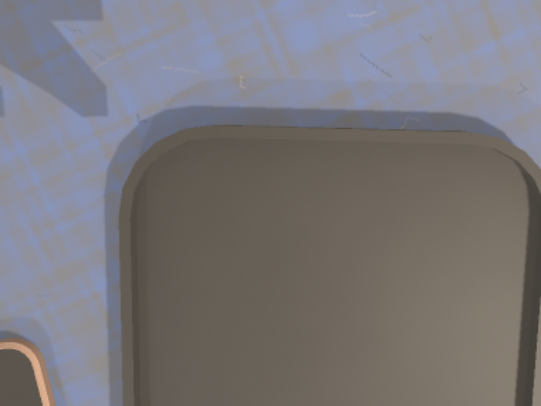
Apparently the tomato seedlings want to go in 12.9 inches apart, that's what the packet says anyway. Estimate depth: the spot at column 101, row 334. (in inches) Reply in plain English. Close to 11.7 inches.
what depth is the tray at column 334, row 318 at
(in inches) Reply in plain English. Roughly 11.3 inches.
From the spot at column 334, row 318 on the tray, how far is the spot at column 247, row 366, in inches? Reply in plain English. I get 1.5 inches.
